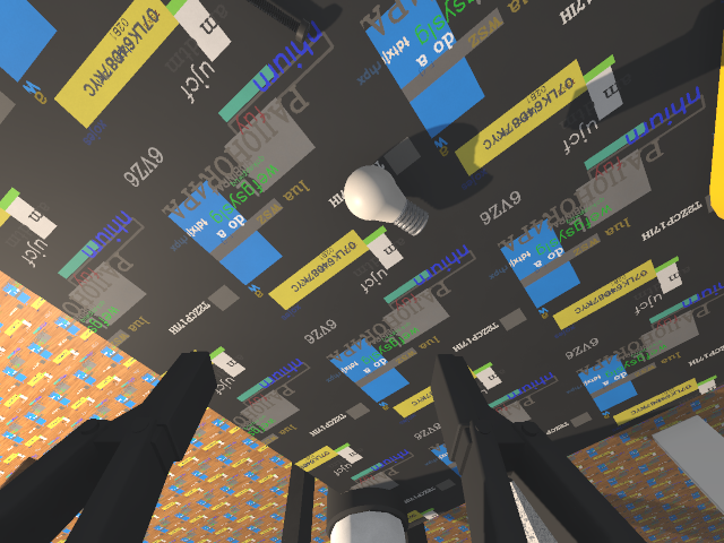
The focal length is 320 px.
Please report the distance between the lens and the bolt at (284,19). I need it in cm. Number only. 15.5
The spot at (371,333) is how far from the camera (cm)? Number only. 25.2
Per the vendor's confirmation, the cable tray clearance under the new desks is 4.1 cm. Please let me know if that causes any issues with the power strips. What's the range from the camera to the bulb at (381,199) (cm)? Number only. 17.4
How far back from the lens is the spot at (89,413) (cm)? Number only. 147.1
